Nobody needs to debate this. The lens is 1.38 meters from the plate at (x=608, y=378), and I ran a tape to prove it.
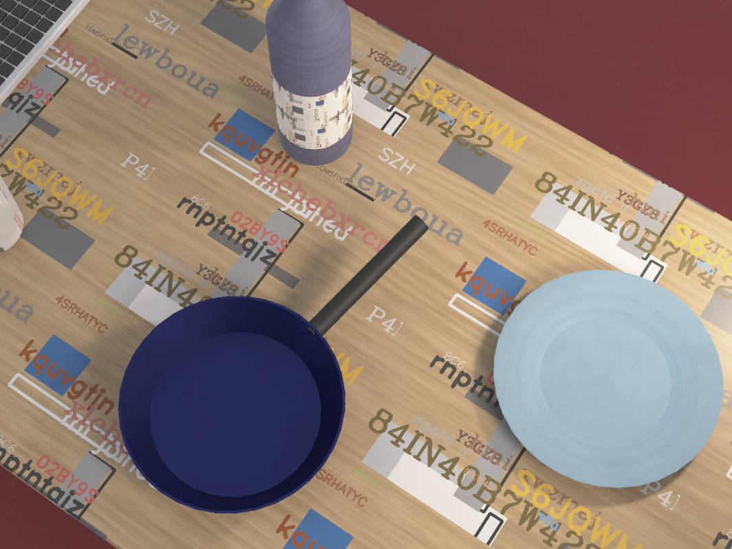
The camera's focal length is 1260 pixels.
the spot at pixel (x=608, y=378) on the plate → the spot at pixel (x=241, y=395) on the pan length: 0.4 meters
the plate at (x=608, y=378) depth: 1.38 meters
